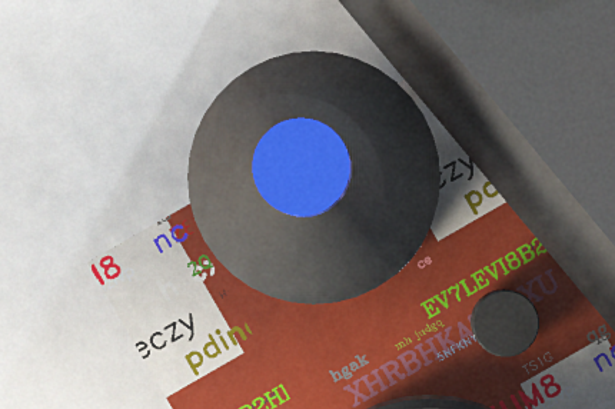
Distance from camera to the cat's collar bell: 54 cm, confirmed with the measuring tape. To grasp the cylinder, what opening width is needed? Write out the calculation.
Distance from the camera ≈ 87.8 cm
Endpoints: (474, 307), (535, 338)
Span in the image = √((535 − 474)² + (338 − 307)²) = 68 px
Focal length ≈ 1940 px
Physical span = distance from the camera × span in the image / focal length = 87.8 × 68 / 1940 = 3.1 cm
